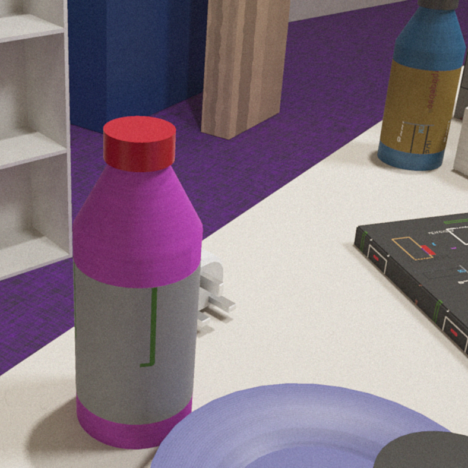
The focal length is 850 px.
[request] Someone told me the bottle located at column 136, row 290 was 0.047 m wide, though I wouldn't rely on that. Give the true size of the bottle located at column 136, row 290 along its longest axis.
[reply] about 0.154 m
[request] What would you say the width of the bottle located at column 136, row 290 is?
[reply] about 0.055 m
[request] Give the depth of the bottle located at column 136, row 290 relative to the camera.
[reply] about 0.355 m
